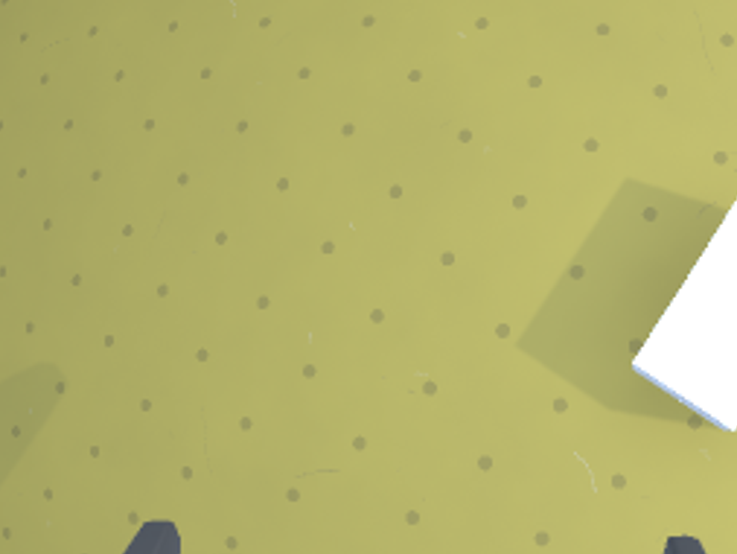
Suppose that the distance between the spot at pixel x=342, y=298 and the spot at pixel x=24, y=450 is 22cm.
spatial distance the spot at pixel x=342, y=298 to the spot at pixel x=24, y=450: 22cm.
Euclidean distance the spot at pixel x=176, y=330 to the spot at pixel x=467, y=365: 16cm.
